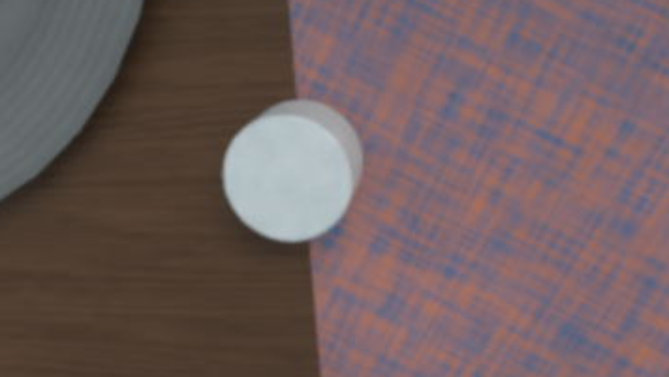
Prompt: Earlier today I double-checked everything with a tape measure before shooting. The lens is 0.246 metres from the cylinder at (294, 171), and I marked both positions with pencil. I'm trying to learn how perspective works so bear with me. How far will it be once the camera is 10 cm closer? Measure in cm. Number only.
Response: 14.6

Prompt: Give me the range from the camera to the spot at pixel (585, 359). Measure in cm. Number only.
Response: 27.7

